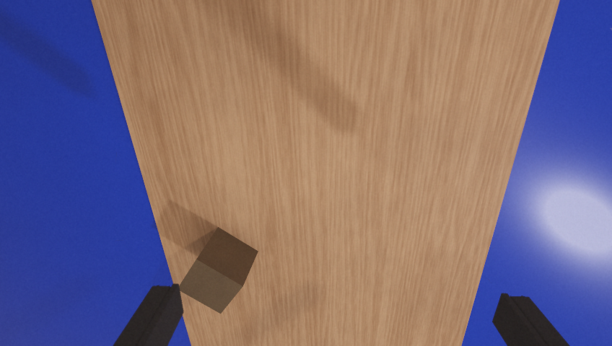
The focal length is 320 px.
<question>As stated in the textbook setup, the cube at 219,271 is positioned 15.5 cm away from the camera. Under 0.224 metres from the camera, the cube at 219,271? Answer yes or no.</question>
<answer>yes</answer>
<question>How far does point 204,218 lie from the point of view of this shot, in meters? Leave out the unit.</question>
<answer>0.175</answer>
